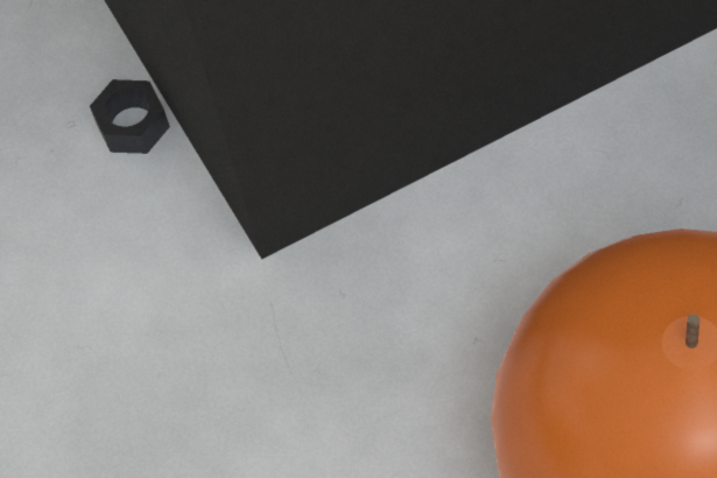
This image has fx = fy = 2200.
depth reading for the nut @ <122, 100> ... 0.547 m.
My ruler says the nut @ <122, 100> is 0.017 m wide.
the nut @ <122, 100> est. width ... 0.017 m.
